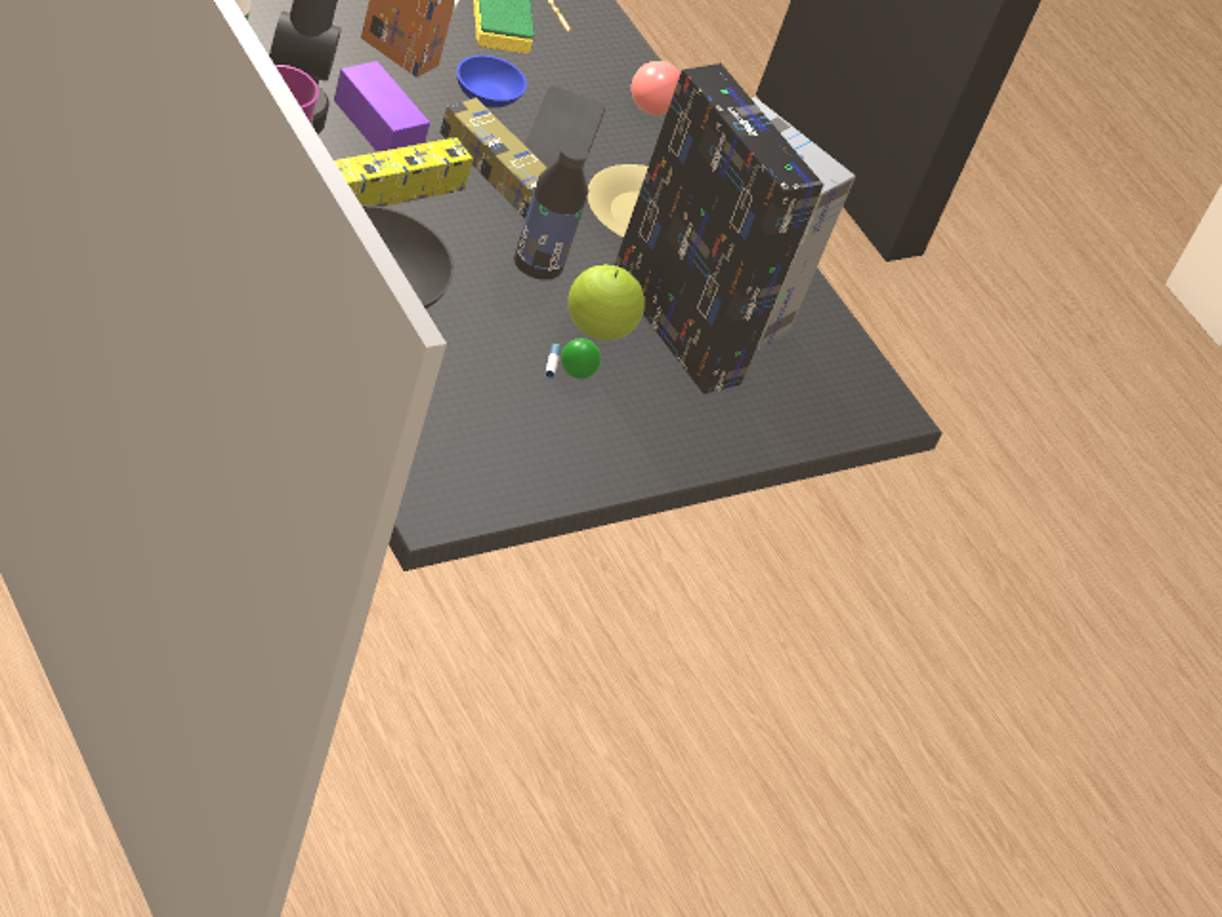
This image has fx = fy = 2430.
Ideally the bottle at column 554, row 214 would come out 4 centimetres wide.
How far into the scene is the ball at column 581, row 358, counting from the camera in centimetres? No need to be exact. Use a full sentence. Seen from the camera, the ball at column 581, row 358 lies at a depth of 253 centimetres.
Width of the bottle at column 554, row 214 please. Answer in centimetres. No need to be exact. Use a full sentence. Width-wise, the bottle at column 554, row 214 comes in at 5 centimetres.
